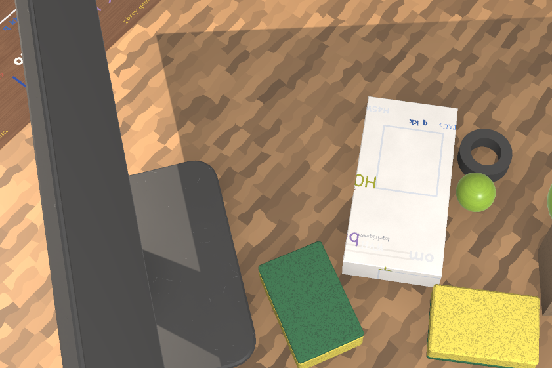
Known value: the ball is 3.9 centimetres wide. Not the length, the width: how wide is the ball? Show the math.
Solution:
Physical size ≈ 3.9 cm (given)
There's nothing to calculate: the width is 3.9 cm.
